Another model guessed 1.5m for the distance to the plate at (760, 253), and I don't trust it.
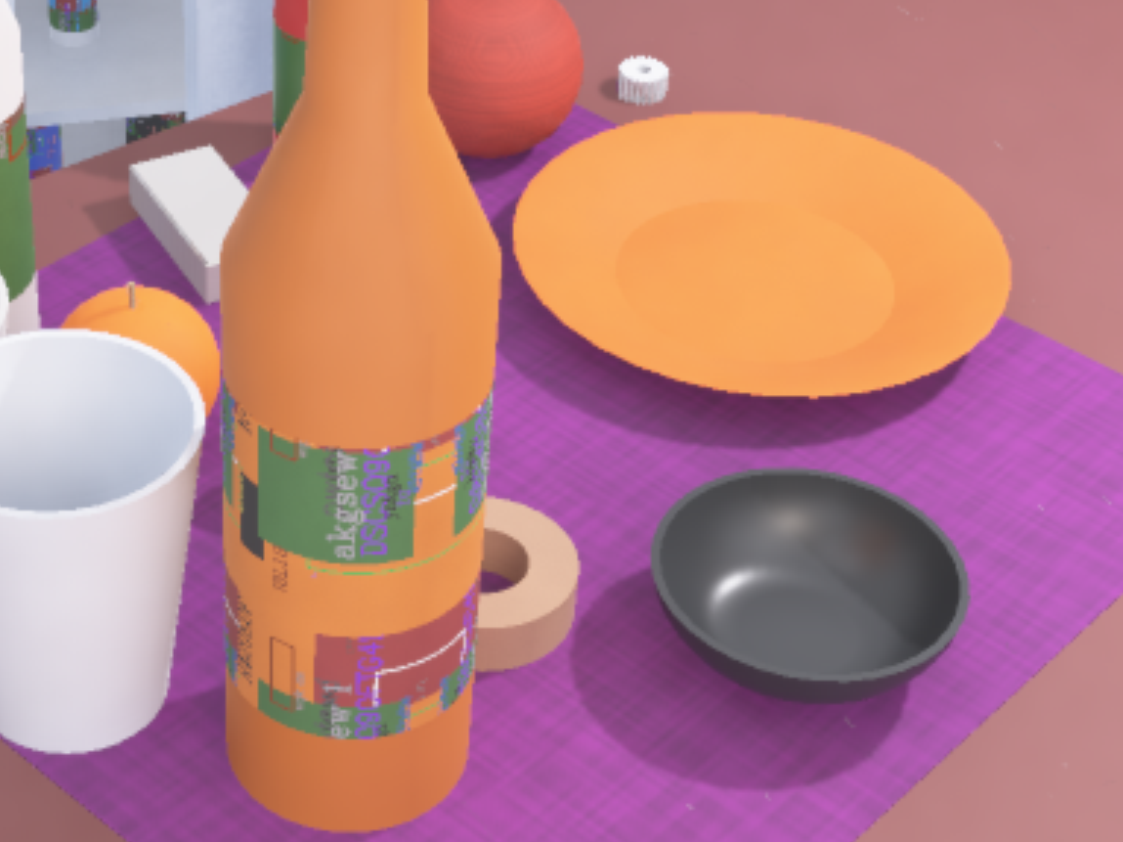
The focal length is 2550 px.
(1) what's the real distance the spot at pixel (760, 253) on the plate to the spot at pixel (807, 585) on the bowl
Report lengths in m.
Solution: 0.192
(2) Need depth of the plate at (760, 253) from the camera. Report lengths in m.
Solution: 1.005
